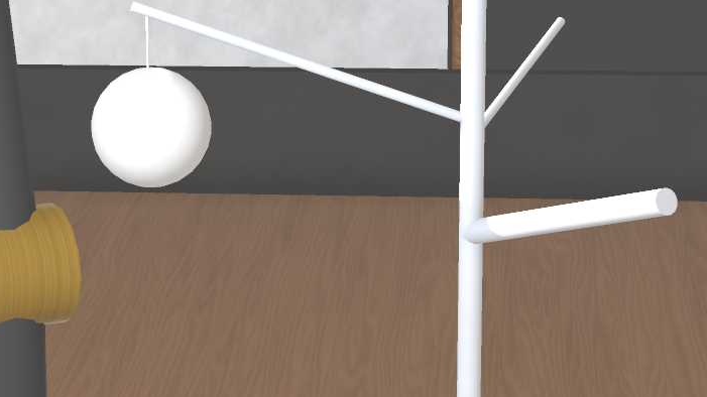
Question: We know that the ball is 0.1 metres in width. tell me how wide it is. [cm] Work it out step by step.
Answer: True size = 10.0 cm (from the question)
Answer: 10.0 cm
